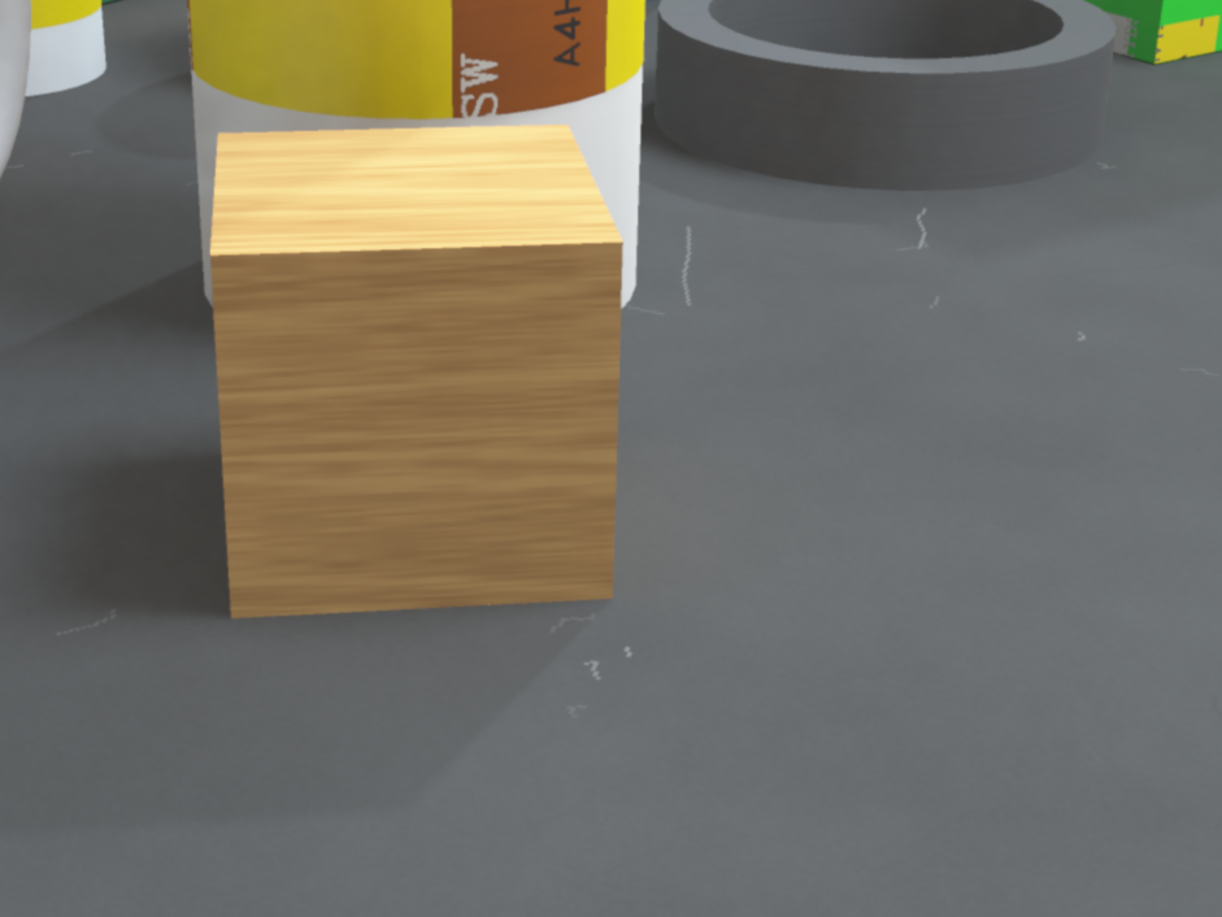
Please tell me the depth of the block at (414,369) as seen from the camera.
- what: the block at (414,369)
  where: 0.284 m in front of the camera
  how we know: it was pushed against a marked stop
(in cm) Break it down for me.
Depth = 28.4 cm, as given
So the depth is 28.4 cm.
